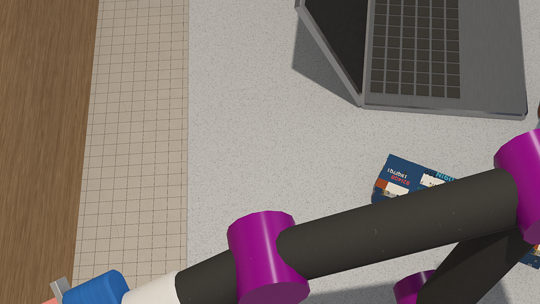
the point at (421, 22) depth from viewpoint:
39.7 inches
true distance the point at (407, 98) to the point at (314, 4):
7.3 inches
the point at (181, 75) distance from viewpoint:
73.3 inches
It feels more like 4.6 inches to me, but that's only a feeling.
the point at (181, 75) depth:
73.3 inches
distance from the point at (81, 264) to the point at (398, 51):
35.8 inches
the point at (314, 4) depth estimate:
33.2 inches
